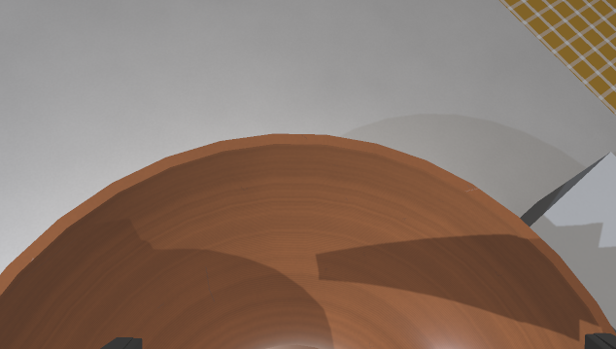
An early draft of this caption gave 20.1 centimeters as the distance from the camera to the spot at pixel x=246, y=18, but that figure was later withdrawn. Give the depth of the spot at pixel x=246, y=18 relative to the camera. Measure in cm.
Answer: 21.5 centimeters.
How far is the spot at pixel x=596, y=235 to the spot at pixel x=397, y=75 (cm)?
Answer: 9.9 centimeters.
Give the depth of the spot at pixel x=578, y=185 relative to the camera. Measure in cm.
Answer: 15.3 centimeters.
